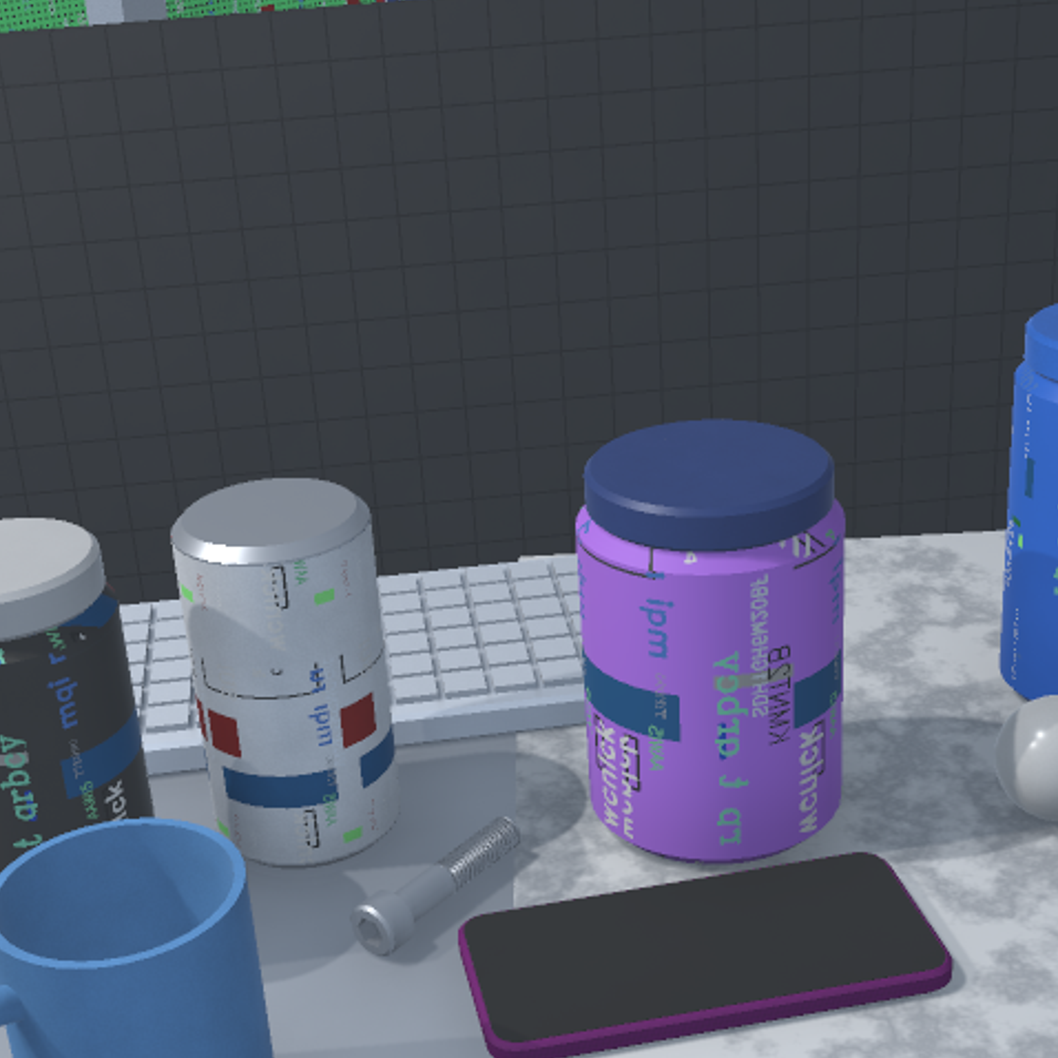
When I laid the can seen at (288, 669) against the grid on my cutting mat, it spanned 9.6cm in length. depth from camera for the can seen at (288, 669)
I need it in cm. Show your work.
True size = 9.6 cm, as given
Endpoints: (263, 481), (323, 864)
Size in pixels = sqrt((323 - 263)^2 + (864 - 481)^2) = 388 px
Focal length ≈ 1900 px
Distance = focal length * true size / size in pixels = 1900 * 9.6 / 388 = 47.0 cm
